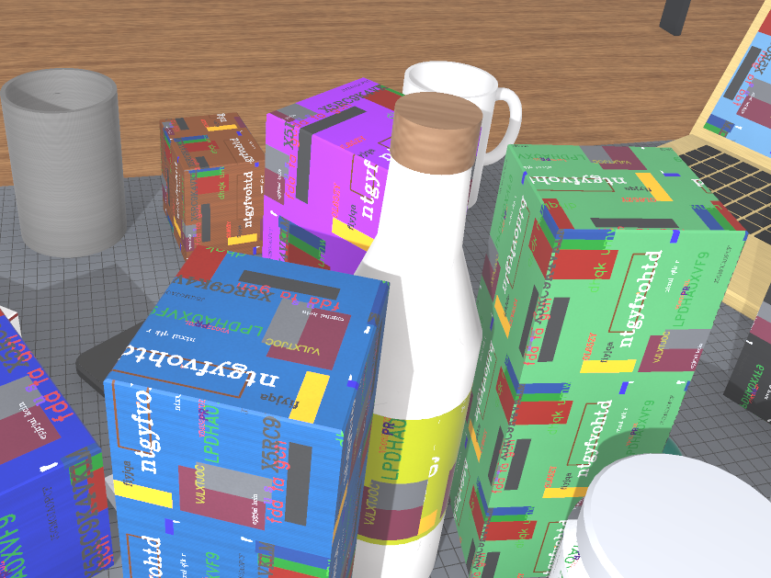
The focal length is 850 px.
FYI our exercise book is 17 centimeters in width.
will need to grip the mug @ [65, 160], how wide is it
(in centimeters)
7 centimeters.
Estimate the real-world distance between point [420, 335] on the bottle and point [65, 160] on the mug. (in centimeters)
33 centimeters.
